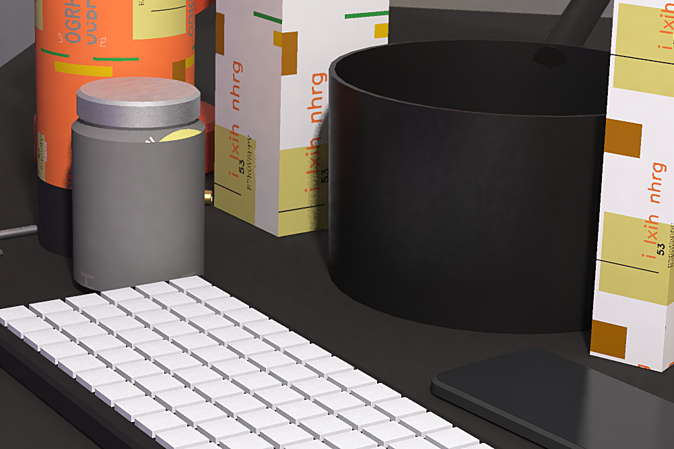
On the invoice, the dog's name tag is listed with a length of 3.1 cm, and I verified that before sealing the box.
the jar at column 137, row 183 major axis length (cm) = 11
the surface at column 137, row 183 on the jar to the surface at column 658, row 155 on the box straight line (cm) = 27
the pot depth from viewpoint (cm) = 89
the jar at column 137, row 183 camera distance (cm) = 91
